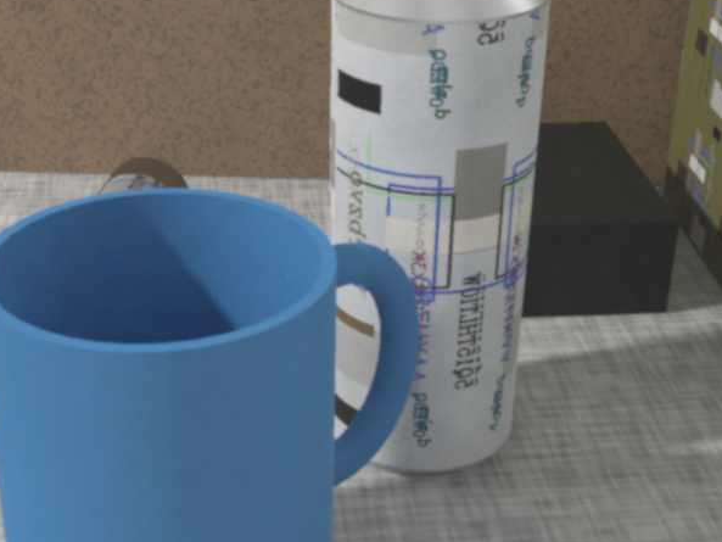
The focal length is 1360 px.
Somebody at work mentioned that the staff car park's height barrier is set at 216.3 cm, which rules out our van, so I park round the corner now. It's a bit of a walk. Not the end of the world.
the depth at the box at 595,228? The box at 595,228 sits about 44.8 cm away.
